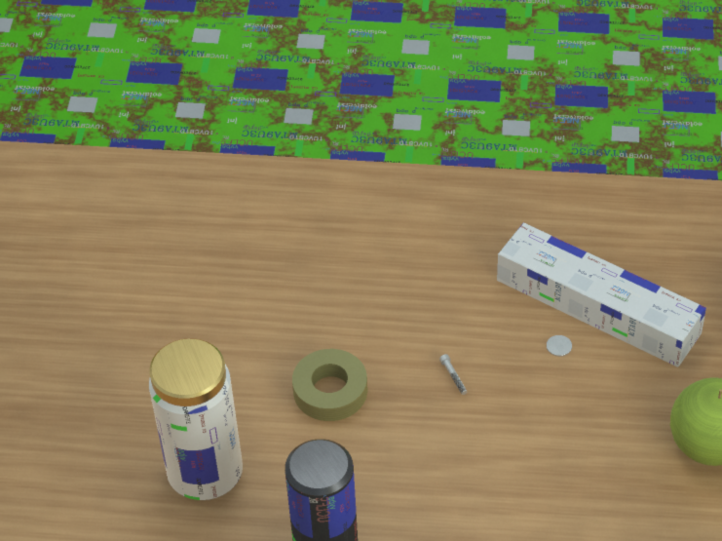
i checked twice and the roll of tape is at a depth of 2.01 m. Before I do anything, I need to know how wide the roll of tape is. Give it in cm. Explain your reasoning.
Depth = 201.0 cm (your figure)
Endpoints: (292, 385), (366, 385)
Apparent size = 366 − 292 = 74 px
Focal length ≈ 1850 px
True size = depth × apparent size ÷ focal length = 201.0 × 74 ÷ 1850 = 8.0 cm
